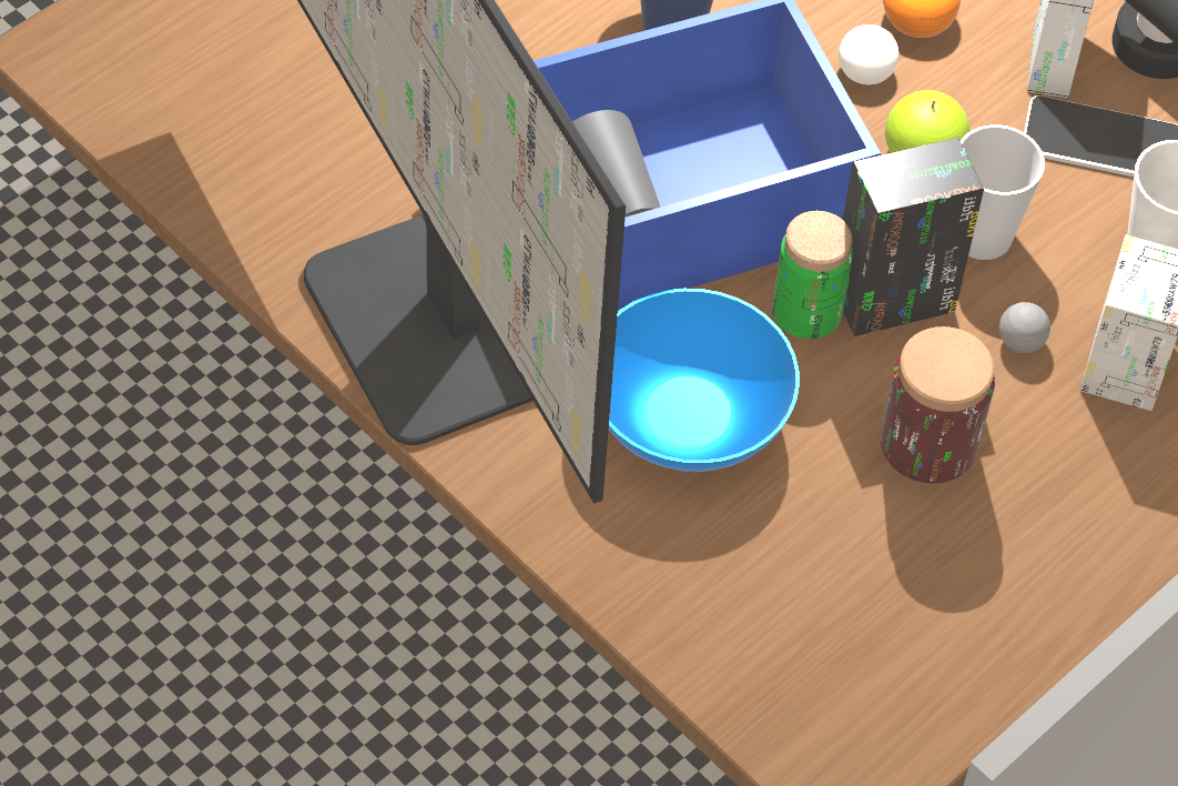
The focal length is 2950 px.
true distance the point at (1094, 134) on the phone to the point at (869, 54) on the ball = 0.22m
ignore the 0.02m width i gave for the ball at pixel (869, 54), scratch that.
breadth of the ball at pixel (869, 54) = 0.05m
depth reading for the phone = 2.76m
